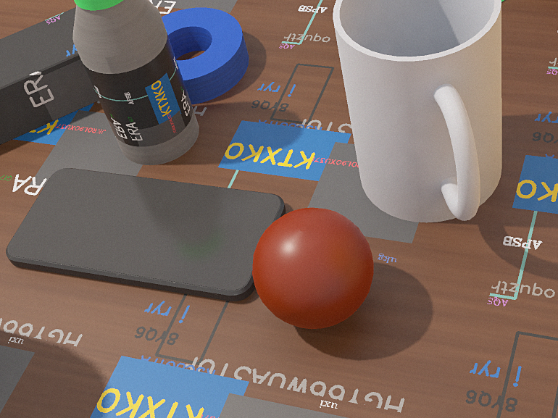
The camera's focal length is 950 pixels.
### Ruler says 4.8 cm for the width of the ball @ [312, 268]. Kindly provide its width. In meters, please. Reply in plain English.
I'll go with the given 0.048 m.

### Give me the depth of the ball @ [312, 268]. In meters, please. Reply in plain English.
That's 0.365 m.

